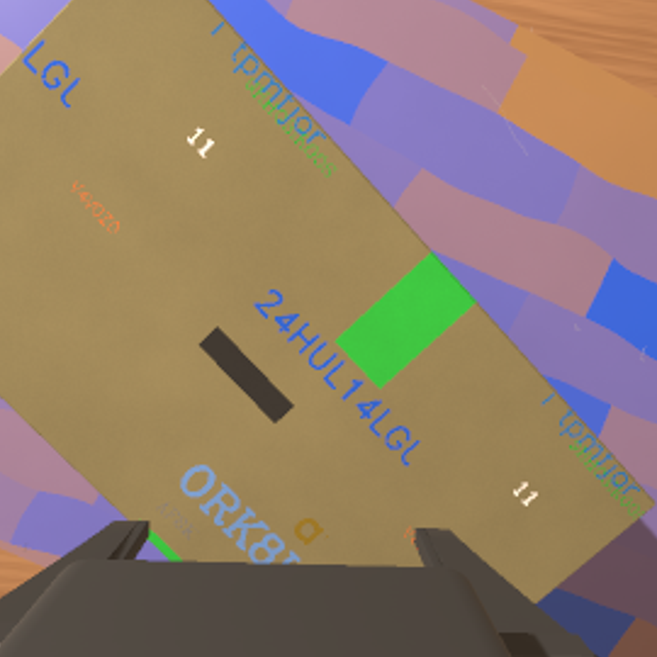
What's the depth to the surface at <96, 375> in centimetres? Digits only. 16.7
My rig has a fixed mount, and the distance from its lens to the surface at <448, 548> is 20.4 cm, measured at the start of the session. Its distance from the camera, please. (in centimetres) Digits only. 20.4
